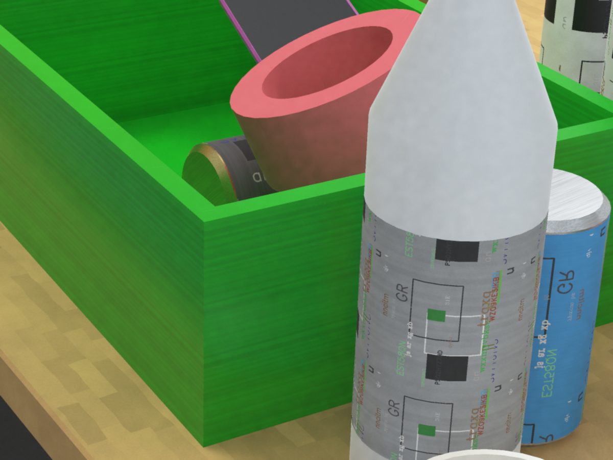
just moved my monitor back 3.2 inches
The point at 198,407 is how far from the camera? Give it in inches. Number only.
28.5

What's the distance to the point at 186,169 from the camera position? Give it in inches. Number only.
35.3

